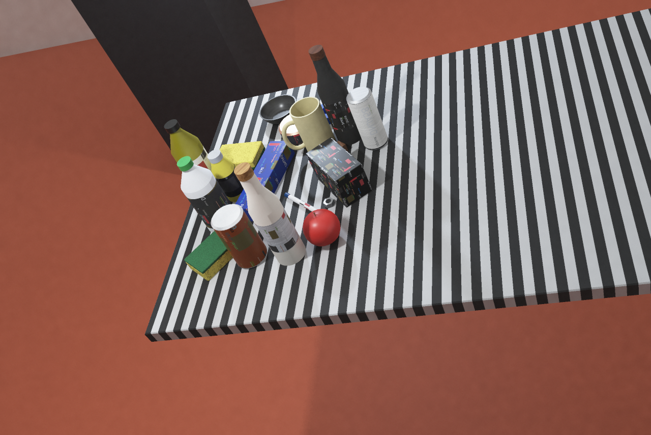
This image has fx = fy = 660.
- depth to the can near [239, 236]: 48.6in.
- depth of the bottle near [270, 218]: 46.4in.
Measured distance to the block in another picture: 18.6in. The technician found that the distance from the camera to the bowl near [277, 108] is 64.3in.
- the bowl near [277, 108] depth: 64.3in.
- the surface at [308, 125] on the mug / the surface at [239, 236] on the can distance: 12.1in.
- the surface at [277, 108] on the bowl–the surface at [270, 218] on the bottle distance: 20.8in.
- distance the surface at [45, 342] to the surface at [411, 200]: 77.2in.
